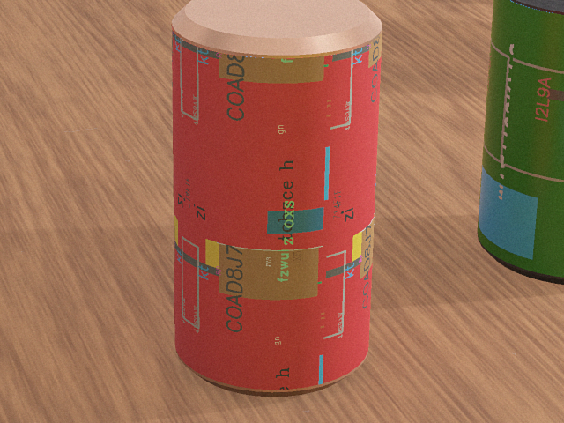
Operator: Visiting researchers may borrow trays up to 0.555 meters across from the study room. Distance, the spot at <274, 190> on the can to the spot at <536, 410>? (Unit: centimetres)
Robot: Around 11.4 cm
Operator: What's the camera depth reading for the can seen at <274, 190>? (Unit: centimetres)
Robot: Around 50.1 cm
